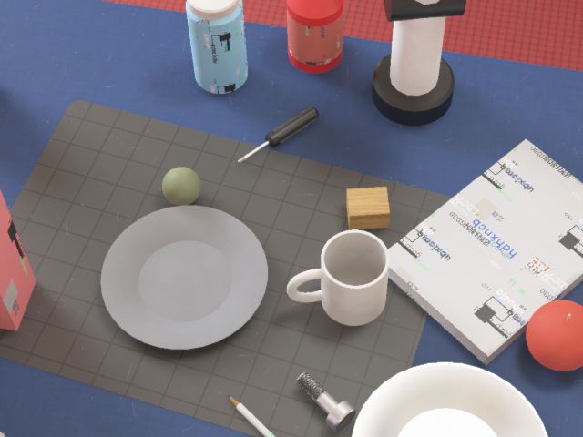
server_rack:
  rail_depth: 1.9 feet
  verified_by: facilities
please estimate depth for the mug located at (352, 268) About 4.2 feet
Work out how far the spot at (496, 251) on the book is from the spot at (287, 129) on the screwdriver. About 0.9 feet
